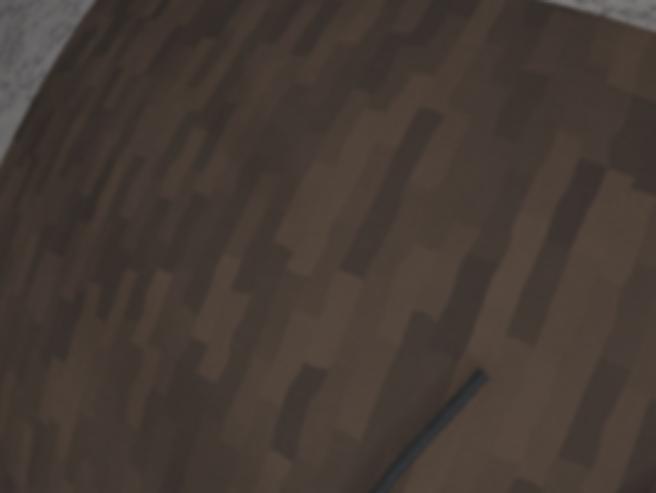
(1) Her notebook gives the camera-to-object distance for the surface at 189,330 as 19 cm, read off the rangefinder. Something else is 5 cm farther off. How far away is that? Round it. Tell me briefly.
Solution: That comes to 24 cm.
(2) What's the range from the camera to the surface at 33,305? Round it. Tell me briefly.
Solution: Depth: 24 cm.
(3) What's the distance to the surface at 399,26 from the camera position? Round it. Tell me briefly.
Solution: The camera is 20 cm from the surface at 399,26.
